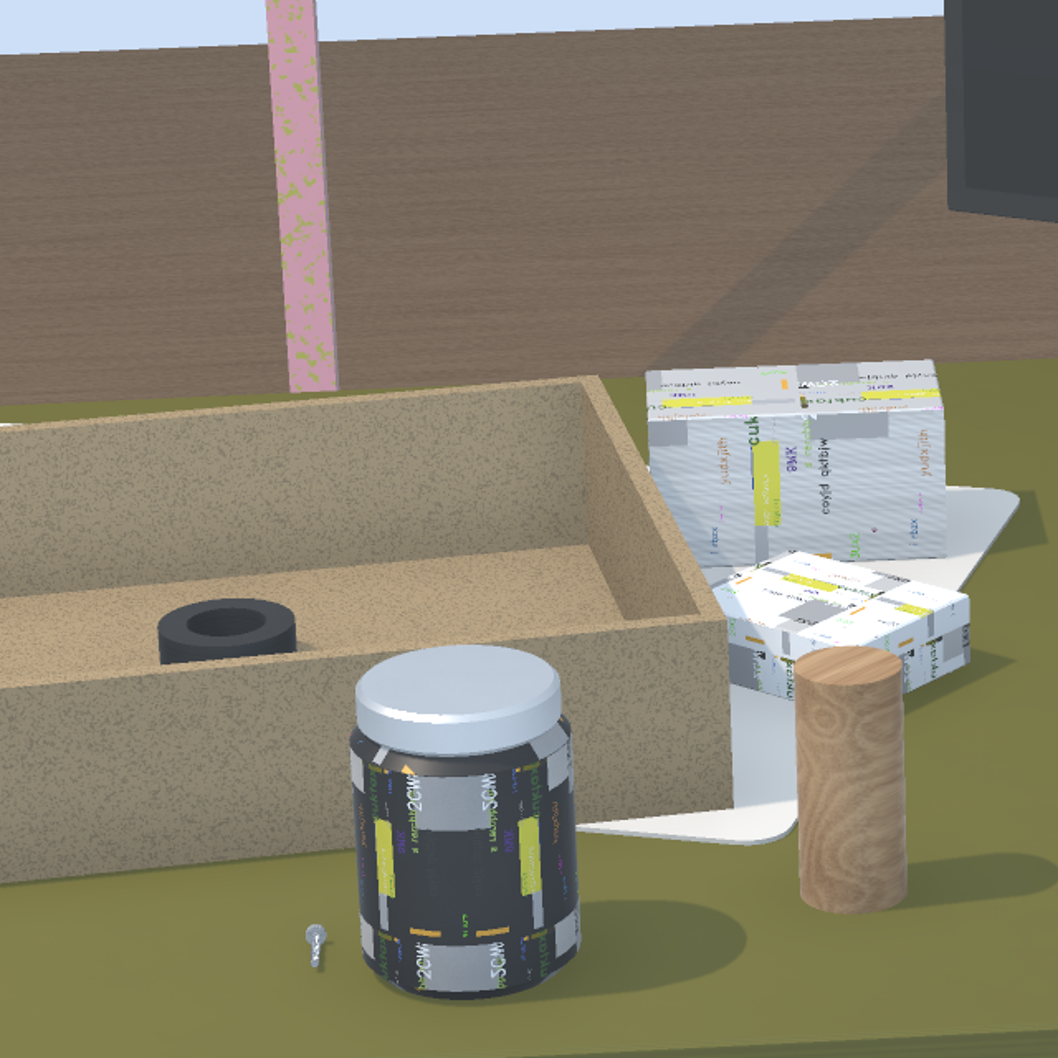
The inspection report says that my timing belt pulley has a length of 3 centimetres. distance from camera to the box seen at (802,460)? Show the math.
Real size ≈ 12.2 cm
Edges: (651, 470), (945, 458)
Apparent size = sqrt((945 - 651)^2 + (470 - 458)^2) = 294 px
Focal length ≈ 5150 px
Depth = focal length * real size / apparent size = 5150 * 12.2 / 294 = 213.7 cm
